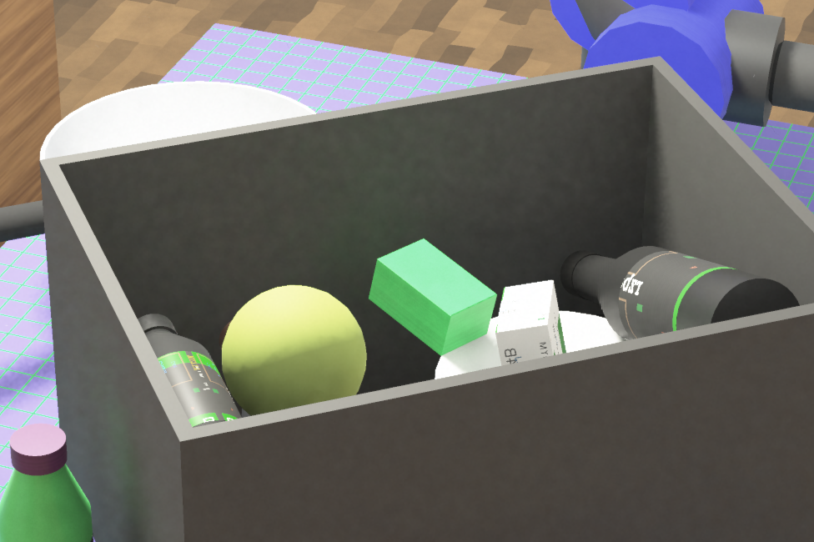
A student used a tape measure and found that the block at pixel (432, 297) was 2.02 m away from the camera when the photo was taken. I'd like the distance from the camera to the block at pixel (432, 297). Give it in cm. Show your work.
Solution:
Depth: about 202.0 cm (as stated)
No estimate is needed, so the answer is 202.0 cm.
